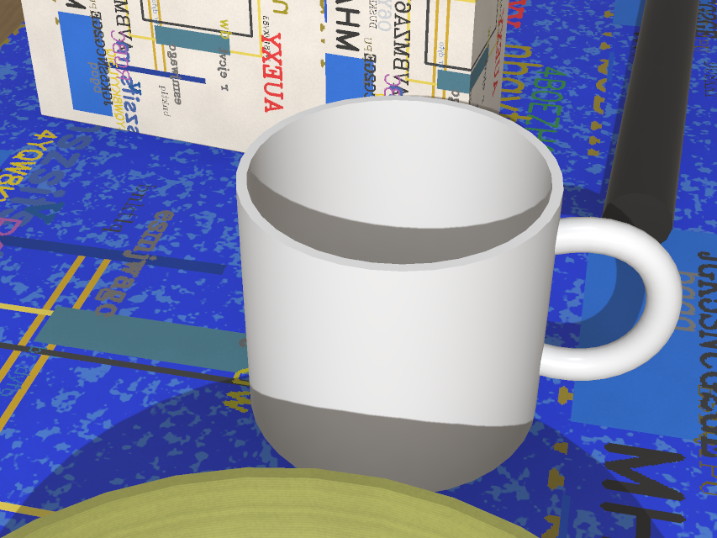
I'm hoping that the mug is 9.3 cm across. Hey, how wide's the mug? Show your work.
Distance from the camera ≈ 33.3 cm
Opposite edges: (244, 305), (678, 274)
Apparent span = √((678 − 244)² + (305 − 274)²) = 435 px
Focal length ≈ 1190 px
Actual span = distance from the camera × apparent span / focal length = 33.3 × 435 / 1190 = 12.2 cm
